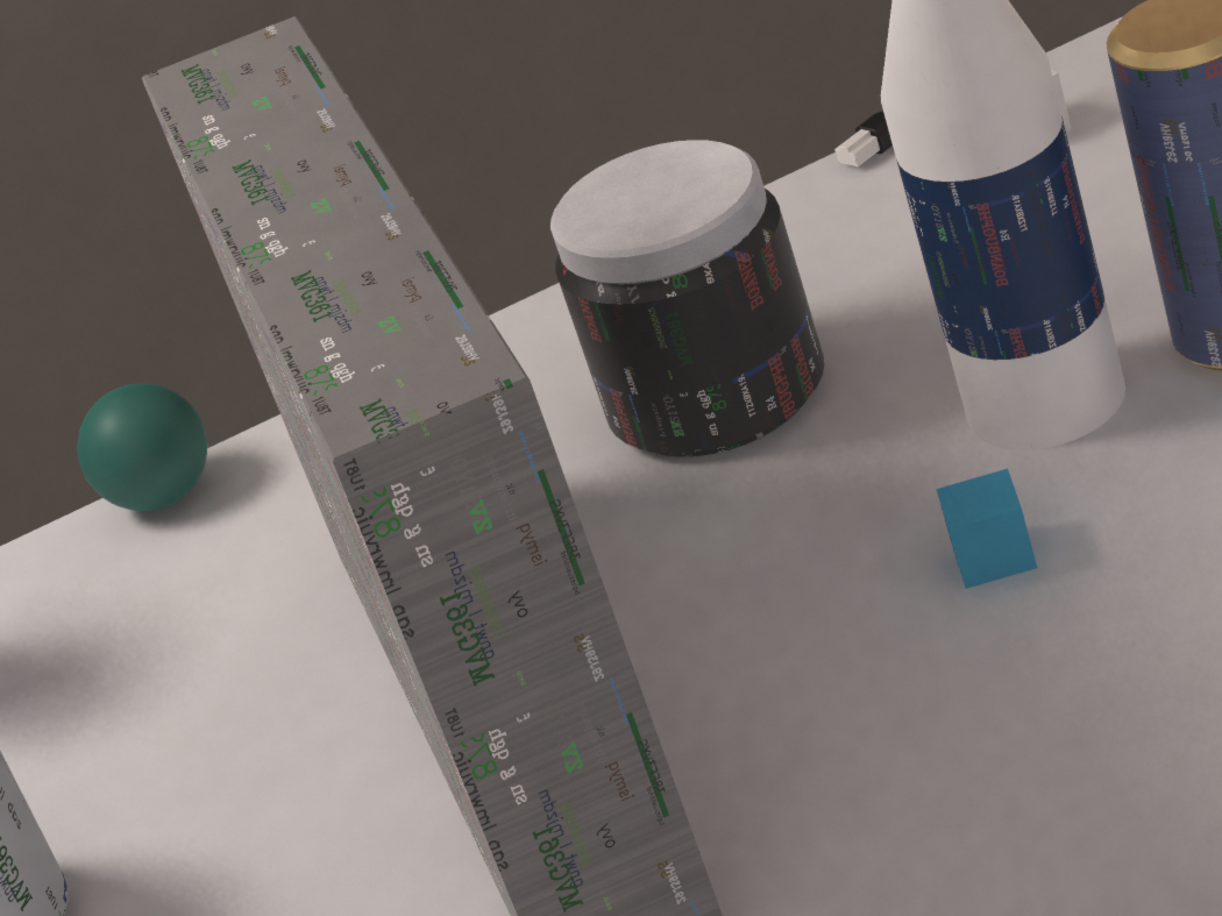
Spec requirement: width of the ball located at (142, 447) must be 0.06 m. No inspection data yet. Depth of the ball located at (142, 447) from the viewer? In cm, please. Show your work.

Actual size ~ 5.0 cm
Edge pixels: (77, 447), (206, 447)
Size in the image = 206 - 77 = 129 px
Focal length ~ 3190 px
Depth = focal length * actual size / size in the image = 3190 * 5.0 / 129 = 123.6 cm
